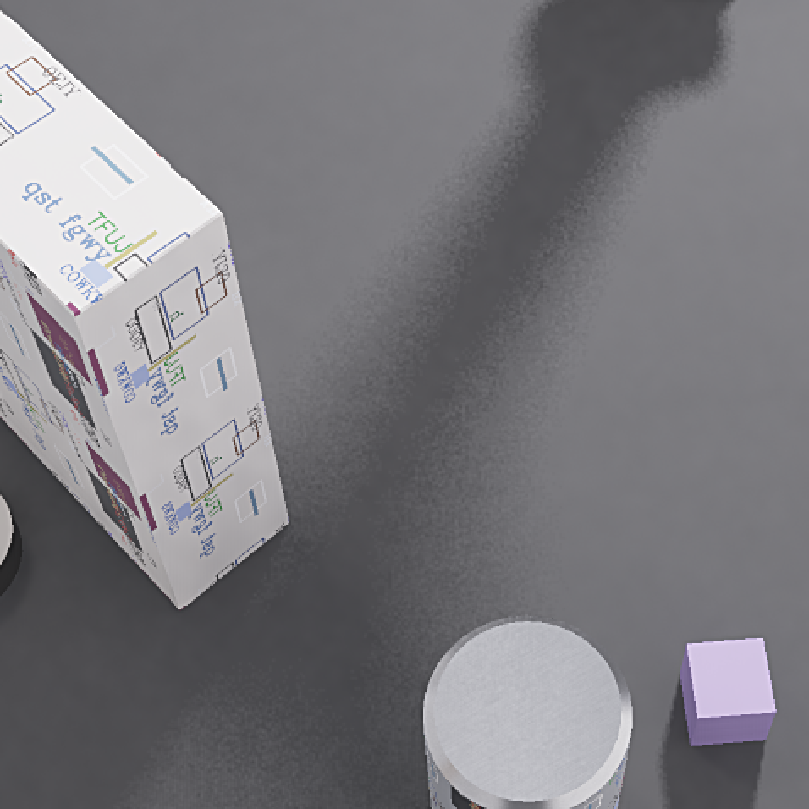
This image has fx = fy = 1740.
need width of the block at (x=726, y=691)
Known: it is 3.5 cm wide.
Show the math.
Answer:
Physical size = 3.5 cm (as stated)
No estimate is needed, so the answer is 3.5 cm.
